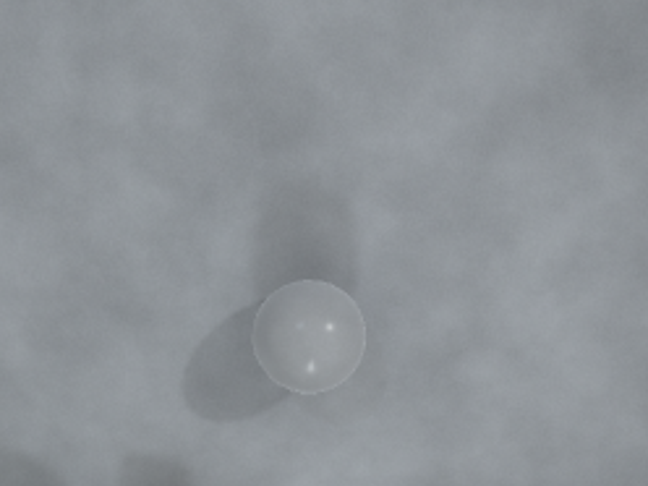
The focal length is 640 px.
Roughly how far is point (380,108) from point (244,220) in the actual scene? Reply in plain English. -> Measured in 3D, the distance from point (380,108) to point (244,220) is 61 millimetres.
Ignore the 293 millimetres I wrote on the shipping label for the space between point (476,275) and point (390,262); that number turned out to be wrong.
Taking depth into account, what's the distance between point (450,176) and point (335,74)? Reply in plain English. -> In the real scene, point (450,176) and point (335,74) are separated by 54 millimetres, point to point.
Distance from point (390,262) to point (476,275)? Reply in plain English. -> A straight line from point (476,275) to point (390,262) would be 33 millimetres long.
